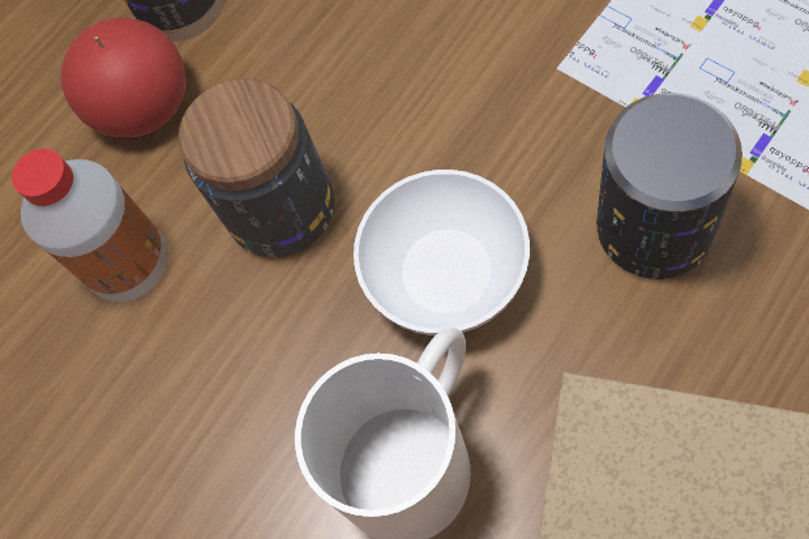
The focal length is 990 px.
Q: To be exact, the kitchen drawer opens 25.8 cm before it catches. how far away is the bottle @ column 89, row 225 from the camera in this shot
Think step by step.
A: Physical size: about 5.5 cm
Endpoints: (53, 256), (121, 187)
Apparent size = sqrt((121 - 53)^2 + (256 - 187)^2) = 97 px
Depth = focal length * physical size / apparent size = 990 * 5.5 / 97 = 56.1 cm
